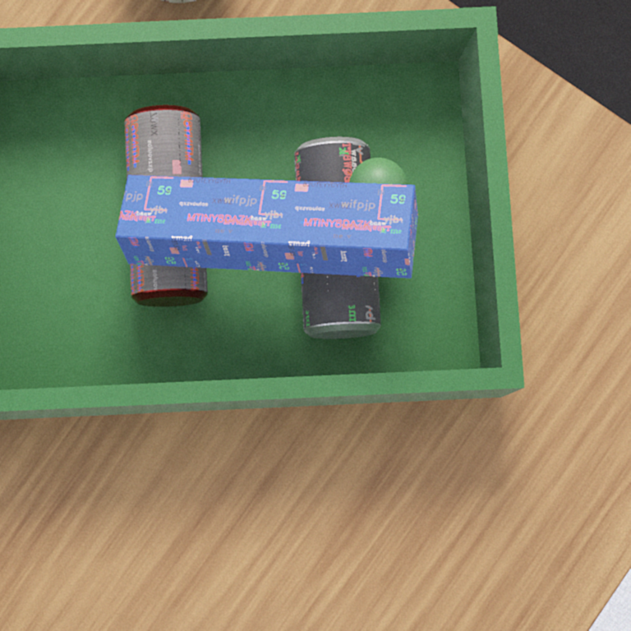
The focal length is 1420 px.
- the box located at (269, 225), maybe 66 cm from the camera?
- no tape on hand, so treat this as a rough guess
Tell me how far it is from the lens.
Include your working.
Actual size ≈ 5.9 cm
Edges: (264, 270), (269, 180)
Apparent size = √((269 − 264)² + (270 − 180)²) = 90 px
Distance = focal length × actual size ÷ apparent size = 1420 × 5.9 ÷ 90 = 93.1 cm
